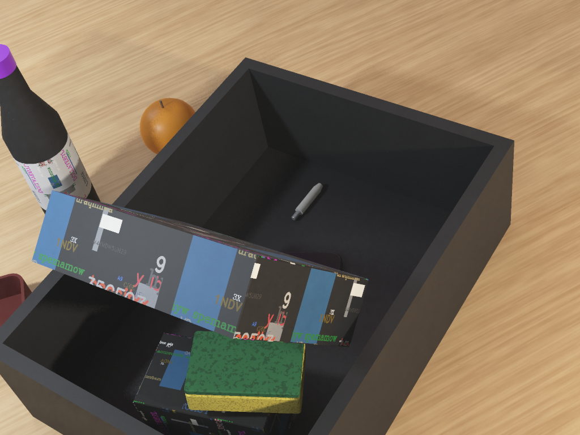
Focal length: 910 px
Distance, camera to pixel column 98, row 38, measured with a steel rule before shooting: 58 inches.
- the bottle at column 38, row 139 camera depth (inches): 42.4
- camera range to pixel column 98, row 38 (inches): 58
